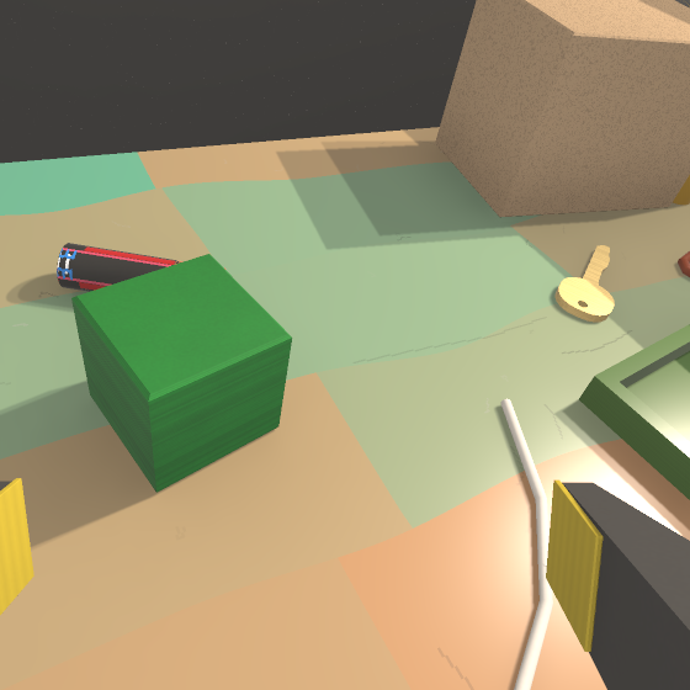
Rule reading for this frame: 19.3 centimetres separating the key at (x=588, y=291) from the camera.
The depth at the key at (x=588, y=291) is 19.3 centimetres.
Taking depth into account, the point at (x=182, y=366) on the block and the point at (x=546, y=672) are 8.5 centimetres apart.
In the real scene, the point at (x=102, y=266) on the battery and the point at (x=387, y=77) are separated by 43.8 centimetres, point to point.
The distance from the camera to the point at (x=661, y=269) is 21.6 centimetres.
